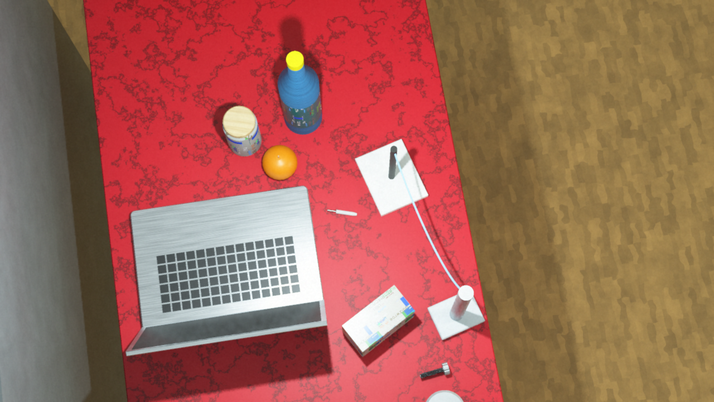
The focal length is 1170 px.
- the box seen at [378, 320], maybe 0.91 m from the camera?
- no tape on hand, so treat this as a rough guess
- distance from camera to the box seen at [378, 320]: 2.15 m.
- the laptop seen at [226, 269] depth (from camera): 2.24 m.
